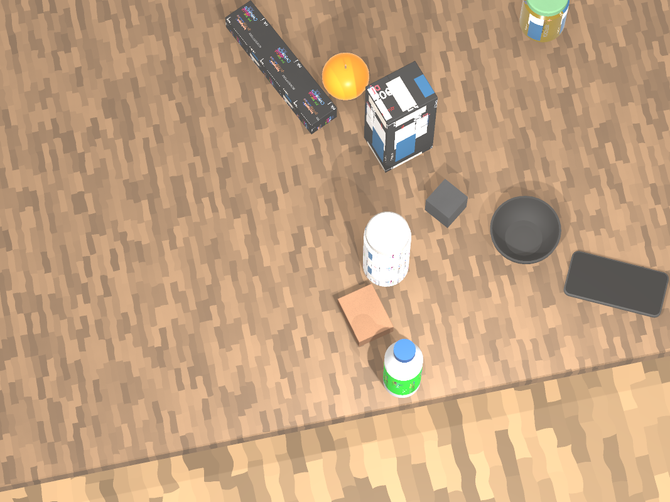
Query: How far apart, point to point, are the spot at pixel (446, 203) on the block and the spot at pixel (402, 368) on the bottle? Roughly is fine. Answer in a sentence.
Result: The direct distance between the spot at pixel (446, 203) on the block and the spot at pixel (402, 368) on the bottle works out to 0.3 m.
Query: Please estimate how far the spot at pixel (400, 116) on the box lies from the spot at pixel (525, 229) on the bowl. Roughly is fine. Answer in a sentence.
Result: In the real scene, the spot at pixel (400, 116) on the box and the spot at pixel (525, 229) on the bowl are separated by 0.3 m, point to point.
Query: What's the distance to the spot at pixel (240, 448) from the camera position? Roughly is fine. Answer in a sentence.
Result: Measured from the camera, the spot at pixel (240, 448) is 4 m away.
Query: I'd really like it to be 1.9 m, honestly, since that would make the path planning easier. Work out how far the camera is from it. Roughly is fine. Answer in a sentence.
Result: The depth of the spot at pixel (240, 448) is 4 m.
